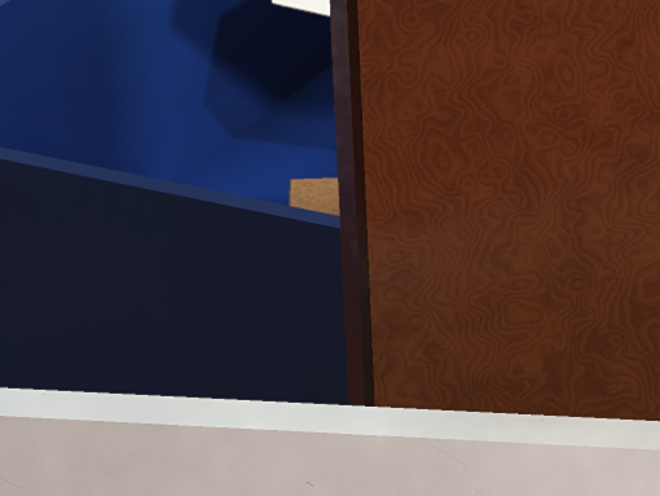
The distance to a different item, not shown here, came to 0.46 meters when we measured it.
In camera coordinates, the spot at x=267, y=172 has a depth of 2.04 meters.
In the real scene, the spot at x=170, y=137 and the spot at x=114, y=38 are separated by 0.1 meters, point to point.
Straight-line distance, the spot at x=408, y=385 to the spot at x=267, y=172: 0.81 meters.
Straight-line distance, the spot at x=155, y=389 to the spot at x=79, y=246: 0.08 meters.
